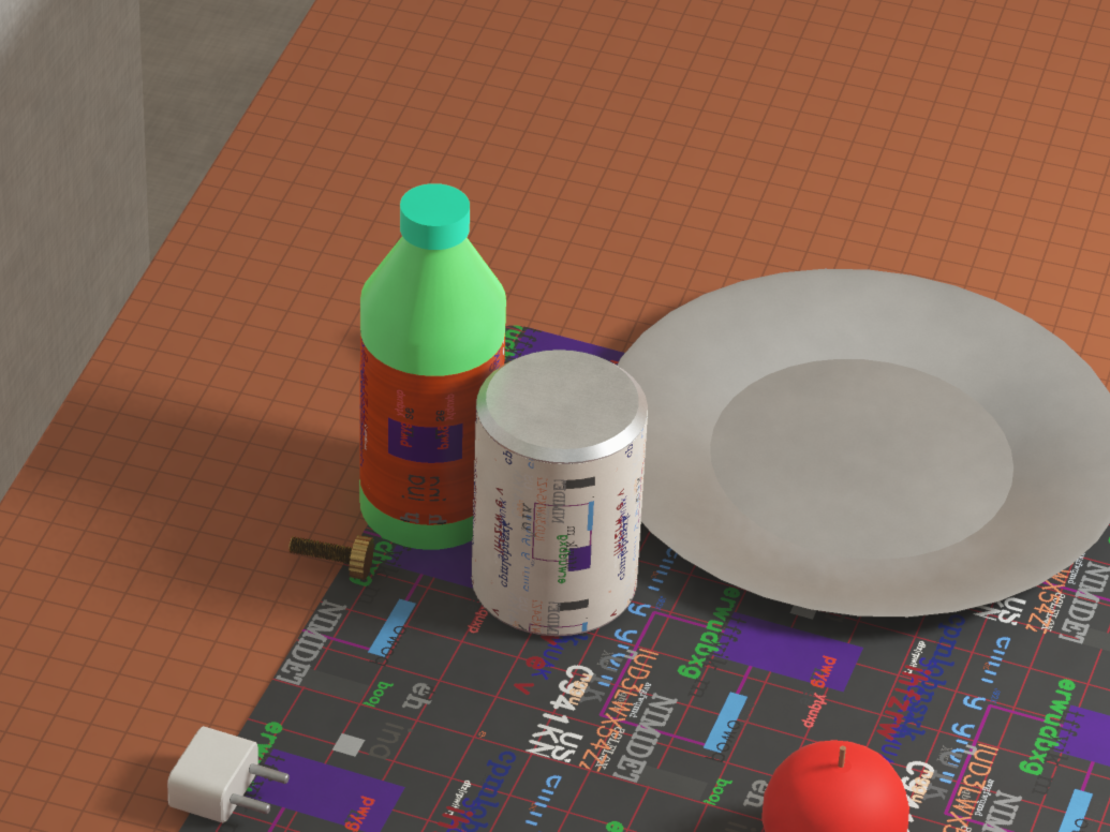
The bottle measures 6 cm across.
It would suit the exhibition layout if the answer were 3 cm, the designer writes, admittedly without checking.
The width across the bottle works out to 6 cm.
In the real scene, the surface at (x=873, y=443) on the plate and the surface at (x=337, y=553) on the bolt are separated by 26 cm, point to point.
